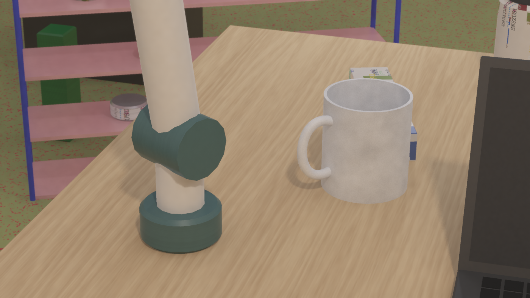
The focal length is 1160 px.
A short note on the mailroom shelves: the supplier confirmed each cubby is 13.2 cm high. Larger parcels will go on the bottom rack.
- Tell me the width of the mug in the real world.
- Looks like 11.2 cm.
